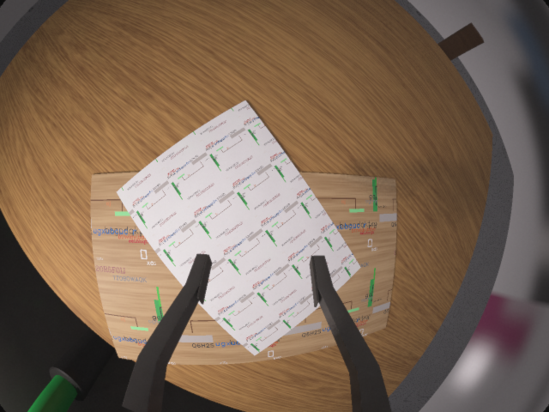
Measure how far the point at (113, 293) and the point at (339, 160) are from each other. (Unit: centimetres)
Around 37.3 centimetres.
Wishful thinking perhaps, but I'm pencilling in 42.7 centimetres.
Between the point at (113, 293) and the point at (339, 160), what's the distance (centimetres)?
Looks like 37.3 centimetres.
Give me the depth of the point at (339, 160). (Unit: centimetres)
Roughly 29.4 centimetres from the viewpoint.
